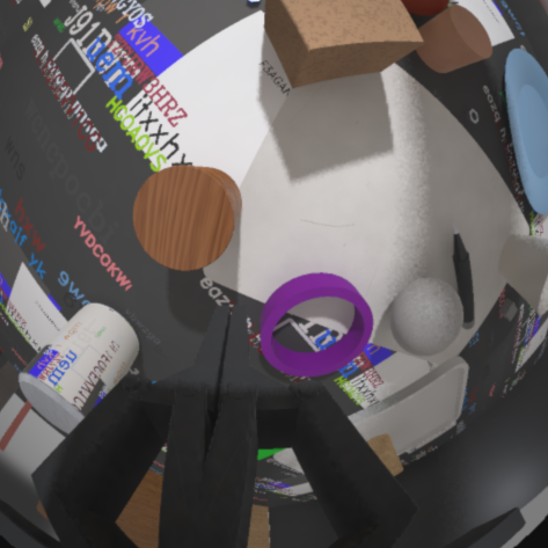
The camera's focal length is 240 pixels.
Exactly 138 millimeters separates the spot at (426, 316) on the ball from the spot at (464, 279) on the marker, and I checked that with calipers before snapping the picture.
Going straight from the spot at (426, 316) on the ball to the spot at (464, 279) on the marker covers 138 millimeters.
